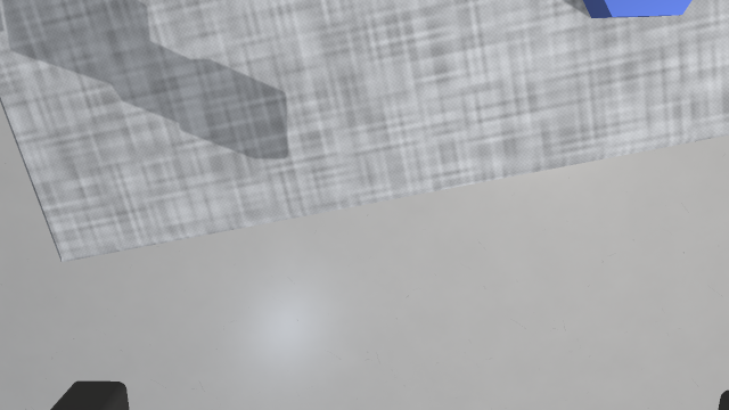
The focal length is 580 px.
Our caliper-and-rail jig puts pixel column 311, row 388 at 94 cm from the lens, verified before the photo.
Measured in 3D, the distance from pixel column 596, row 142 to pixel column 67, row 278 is 91 cm.
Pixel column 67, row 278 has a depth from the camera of 90 cm.
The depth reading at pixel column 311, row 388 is 94 cm.
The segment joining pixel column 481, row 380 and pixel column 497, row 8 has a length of 84 cm.
